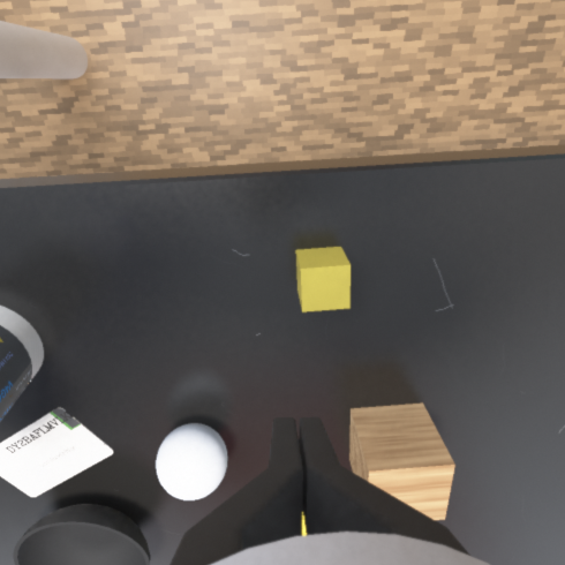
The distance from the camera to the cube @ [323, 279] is 214 millimetres.
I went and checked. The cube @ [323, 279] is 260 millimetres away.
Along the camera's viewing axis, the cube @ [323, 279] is 260 millimetres out.
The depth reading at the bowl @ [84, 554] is 410 millimetres.
